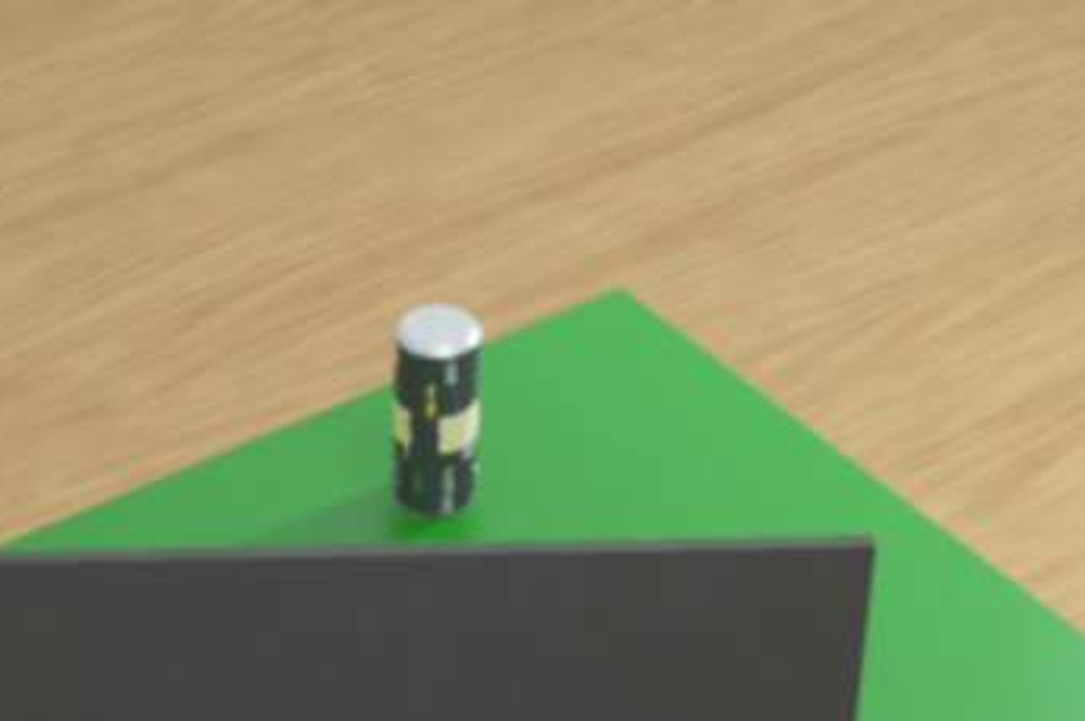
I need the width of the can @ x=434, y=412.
0.05 meters
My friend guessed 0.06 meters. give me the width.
0.05 meters
